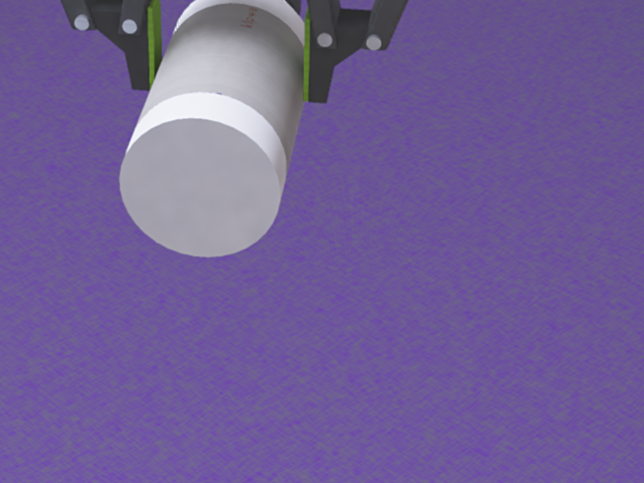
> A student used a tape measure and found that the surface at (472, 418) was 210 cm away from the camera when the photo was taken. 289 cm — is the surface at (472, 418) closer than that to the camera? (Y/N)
Y.
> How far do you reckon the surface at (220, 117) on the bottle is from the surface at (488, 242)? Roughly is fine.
192 cm.
